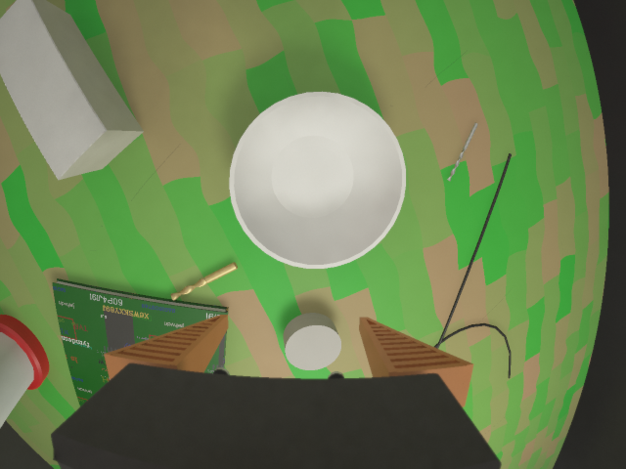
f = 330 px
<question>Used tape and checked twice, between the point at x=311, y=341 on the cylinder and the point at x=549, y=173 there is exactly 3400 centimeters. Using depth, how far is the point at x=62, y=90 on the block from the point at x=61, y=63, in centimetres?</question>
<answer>Estimated: 1.7 centimeters.</answer>
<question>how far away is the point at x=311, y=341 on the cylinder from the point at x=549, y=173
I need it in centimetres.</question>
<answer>Roughly 29.7 centimeters. The 3400 centimeters figure must have the wrong number or unit.</answer>
